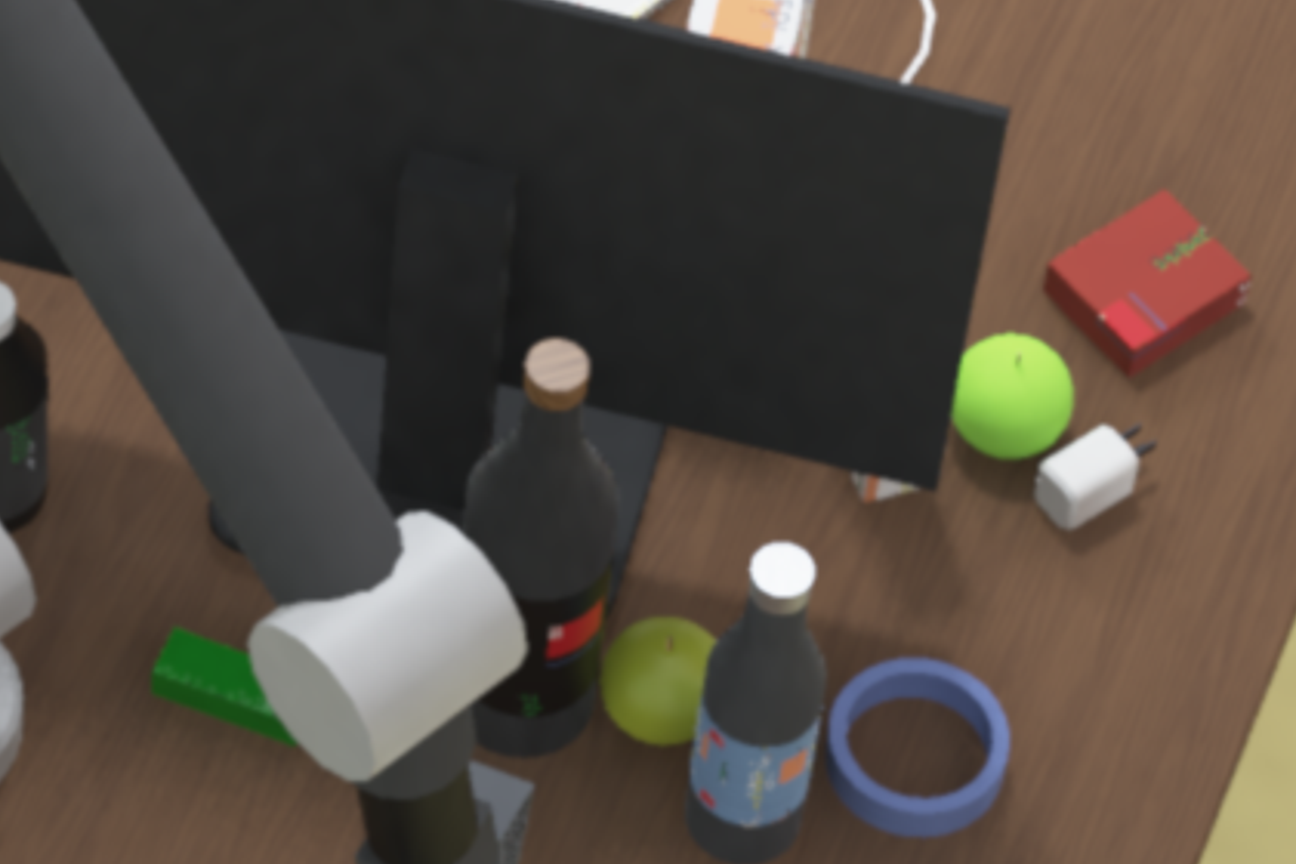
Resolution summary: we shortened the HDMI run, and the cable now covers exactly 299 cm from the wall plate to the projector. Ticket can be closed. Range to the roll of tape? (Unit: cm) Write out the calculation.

Real size ≈ 9.2 cm
Opposite edges: (827, 733), (1004, 762)
Apparent size = √((1004 - 827)² + (762 - 733)²) = 179 px
Focal length ≈ 6920 px
Depth = focal length · real size / apparent size = 6920 · 9.2 / 179 = 355.7 cm
